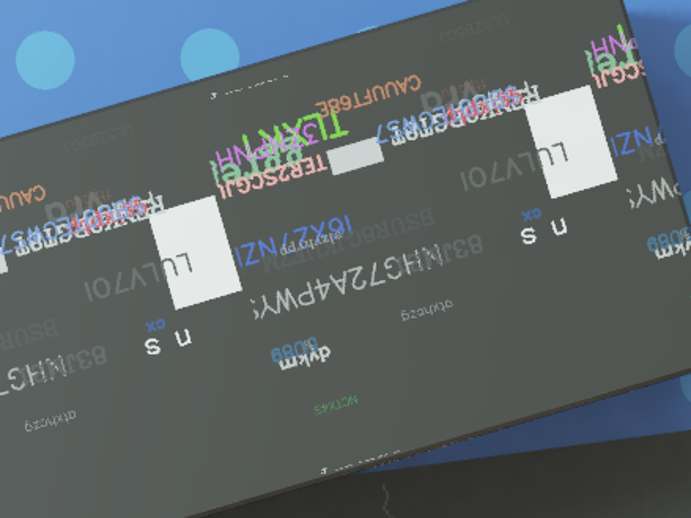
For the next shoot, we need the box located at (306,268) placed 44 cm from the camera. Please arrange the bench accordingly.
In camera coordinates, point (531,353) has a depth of 59 cm.
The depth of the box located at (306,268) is 59 cm.
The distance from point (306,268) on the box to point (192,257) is 2 cm.
